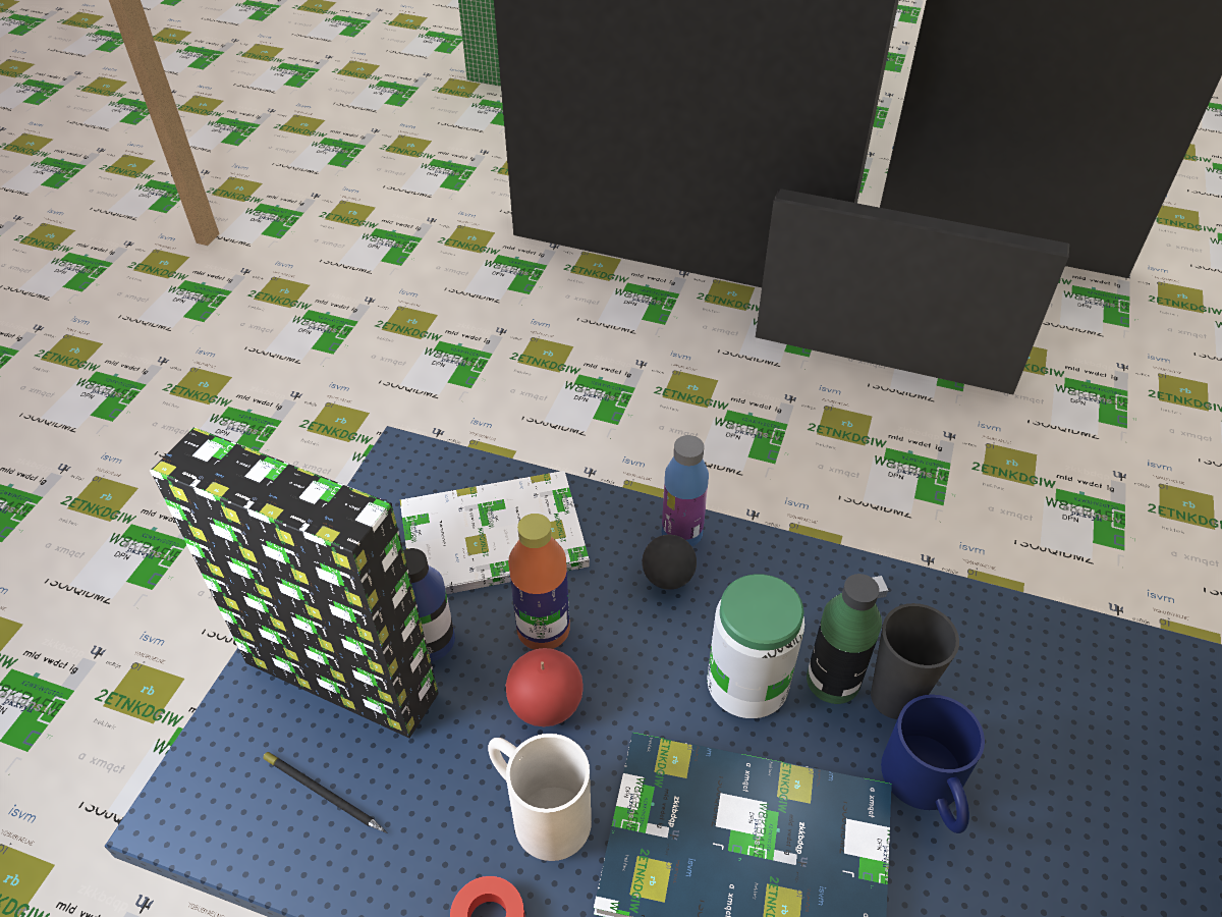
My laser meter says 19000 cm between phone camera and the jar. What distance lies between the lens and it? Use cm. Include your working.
19000 cm can't be right, so I'll go by the picture.
True size ≈ 7.6 cm
Edge pixels: (712, 637), (797, 654)
Size in the image = √((797 - 712)² + (654 - 637)²) = 87 px
Focal length ≈ 1050 px
Depth = focal length × true size / size in the image = 1050 × 7.6 / 87 = 91.7 cm
